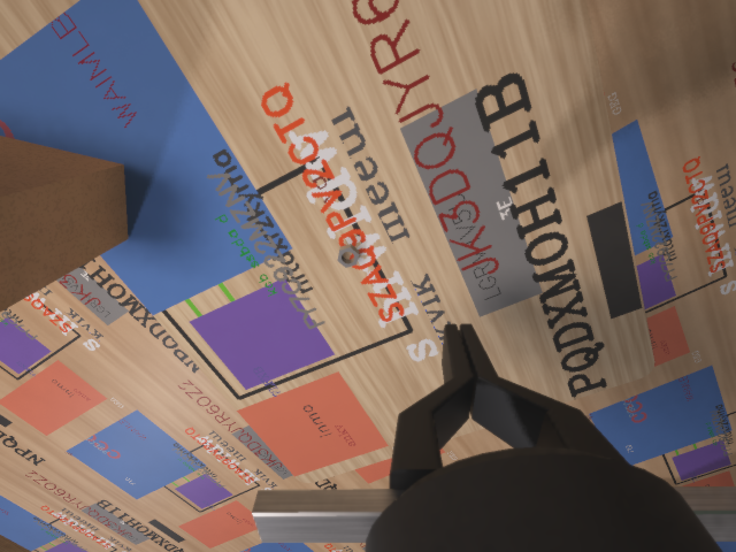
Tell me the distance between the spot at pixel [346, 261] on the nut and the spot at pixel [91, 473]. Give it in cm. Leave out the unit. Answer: 25
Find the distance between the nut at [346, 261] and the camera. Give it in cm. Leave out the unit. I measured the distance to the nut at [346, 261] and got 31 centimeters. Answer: 31
